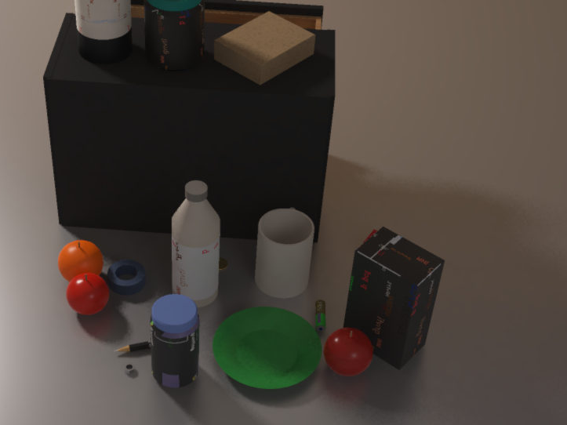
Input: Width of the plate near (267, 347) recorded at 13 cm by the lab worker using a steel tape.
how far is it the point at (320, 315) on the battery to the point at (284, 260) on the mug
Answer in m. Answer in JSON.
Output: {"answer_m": 0.08}
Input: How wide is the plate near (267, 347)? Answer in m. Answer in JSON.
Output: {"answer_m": 0.13}
